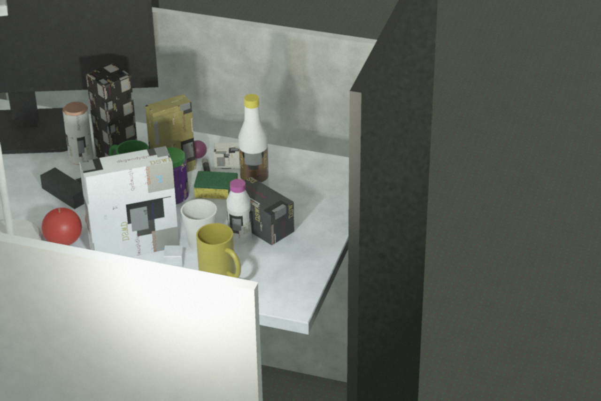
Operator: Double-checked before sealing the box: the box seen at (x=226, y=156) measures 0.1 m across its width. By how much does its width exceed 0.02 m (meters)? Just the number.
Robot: 0.08
